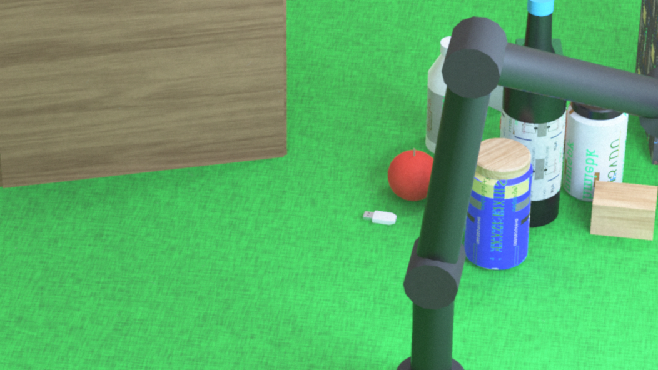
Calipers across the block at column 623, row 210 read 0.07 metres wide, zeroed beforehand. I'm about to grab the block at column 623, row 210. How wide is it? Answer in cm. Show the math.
Physical span ≈ 7.0 cm (from the question)
No estimate is needed, so the answer is 7.0 cm.
